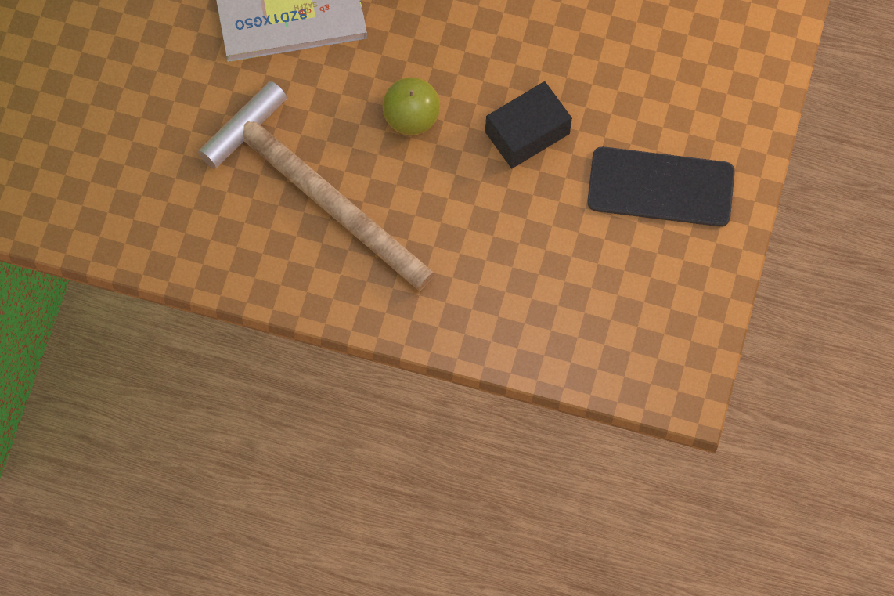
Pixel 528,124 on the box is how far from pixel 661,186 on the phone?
0.16m

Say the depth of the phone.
2.78m

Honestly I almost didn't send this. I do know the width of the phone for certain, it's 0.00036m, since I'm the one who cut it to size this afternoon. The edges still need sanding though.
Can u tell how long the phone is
0.15m

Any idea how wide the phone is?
About 0.07m, going by the photo. Is 0.00036m a typo?

